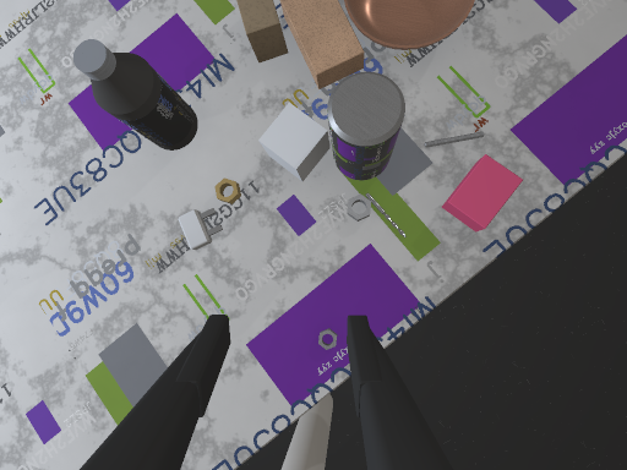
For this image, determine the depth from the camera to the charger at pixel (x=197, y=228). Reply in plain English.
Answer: I'd say 42.2 centimetres.
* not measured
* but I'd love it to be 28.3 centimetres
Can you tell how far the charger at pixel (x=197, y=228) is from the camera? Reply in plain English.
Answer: I'd estimate 42.2 centimetres.
